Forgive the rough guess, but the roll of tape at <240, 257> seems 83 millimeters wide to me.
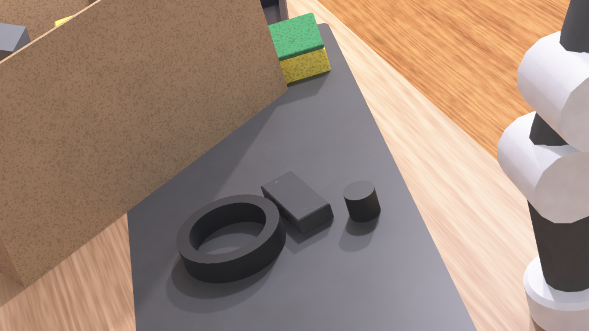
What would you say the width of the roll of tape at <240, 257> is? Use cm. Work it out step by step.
Depth: about 106.8 cm
Endpoints: (181, 258), (281, 219)
Apparent size = sqrt((281 - 181)^2 + (258 - 219)^2) = 107 px
Focal length: about 1150 px
Physical size = depth * apparent size / focal length = 106.8 * 107 / 1150 = 9.9 cm
